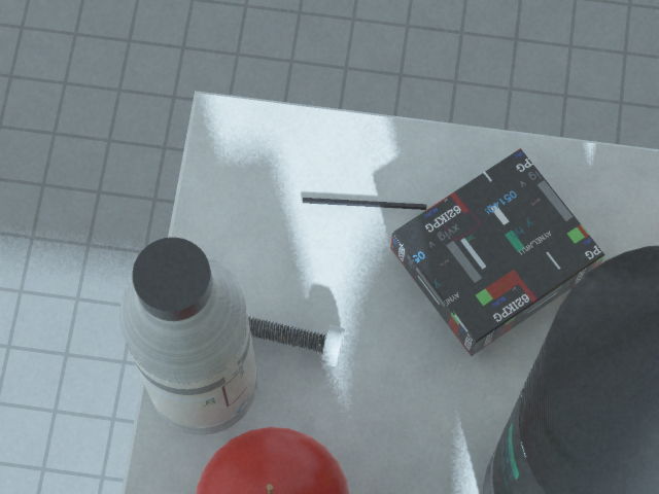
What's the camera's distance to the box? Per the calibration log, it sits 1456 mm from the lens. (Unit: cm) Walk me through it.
Distance = 145.6 cm (given)
There's nothing to calculate: the depth is 145.6 cm.
